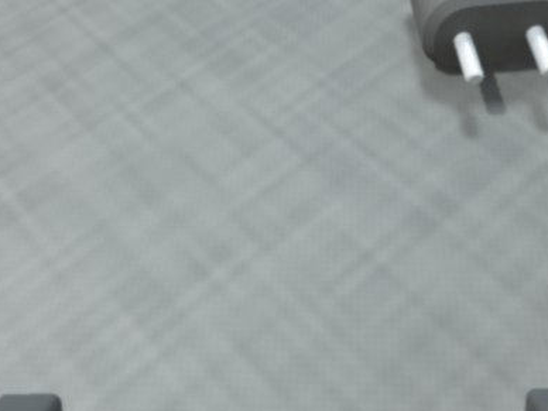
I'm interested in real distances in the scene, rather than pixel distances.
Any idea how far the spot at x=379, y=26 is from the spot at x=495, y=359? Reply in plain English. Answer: Close to 10.6 cm.
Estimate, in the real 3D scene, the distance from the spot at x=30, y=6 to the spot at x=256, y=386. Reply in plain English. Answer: approx 14.8 cm
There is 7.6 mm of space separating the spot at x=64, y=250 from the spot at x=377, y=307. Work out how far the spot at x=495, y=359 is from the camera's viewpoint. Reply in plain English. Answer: 13.2 cm from the camera.
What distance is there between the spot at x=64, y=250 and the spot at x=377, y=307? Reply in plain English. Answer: About 7.6 cm, going by the photo. Is 7.6 mm a typo?
